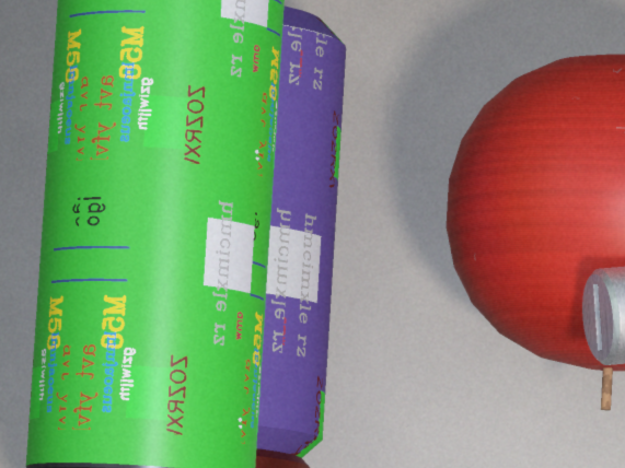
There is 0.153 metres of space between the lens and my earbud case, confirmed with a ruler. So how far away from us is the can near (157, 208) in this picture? 1.059 metres.
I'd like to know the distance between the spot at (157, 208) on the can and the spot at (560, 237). 0.105 metres.
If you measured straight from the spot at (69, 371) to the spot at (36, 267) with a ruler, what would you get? 0.117 metres.
